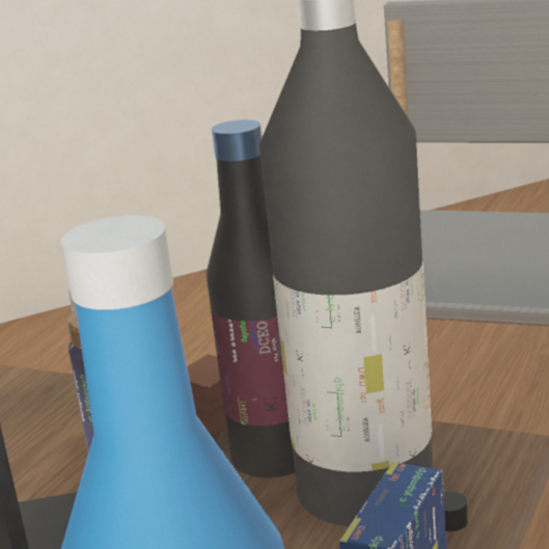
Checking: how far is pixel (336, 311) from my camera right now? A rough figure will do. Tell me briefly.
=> The distance from the camera to pixel (336, 311) is 25 inches.
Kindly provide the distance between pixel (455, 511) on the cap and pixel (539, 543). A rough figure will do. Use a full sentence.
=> In the real scene, pixel (455, 511) on the cap and pixel (539, 543) are separated by 53 inches, point to point.
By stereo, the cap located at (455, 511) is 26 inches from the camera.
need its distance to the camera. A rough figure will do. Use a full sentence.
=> The camera sees the cap located at (455, 511) at a depth of 26 inches.
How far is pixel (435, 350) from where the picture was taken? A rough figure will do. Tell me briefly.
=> In camera coordinates, pixel (435, 350) has a depth of 102 inches.
